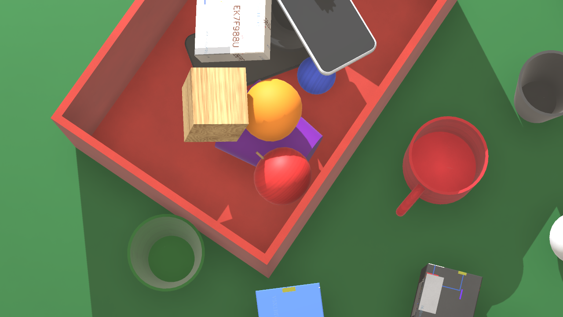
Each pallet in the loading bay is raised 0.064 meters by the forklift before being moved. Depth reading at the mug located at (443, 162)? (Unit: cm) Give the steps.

Physical span ≈ 8.8 cm
Edge pixels: (403, 163), (483, 174)
Apparent span = √((483 − 403)² + (174 − 163)²) = 81 px
Focal length ≈ 1400 px
Depth = focal length × physical span ÷ apparent span = 1400 × 8.8 ÷ 81 = 152.1 cm
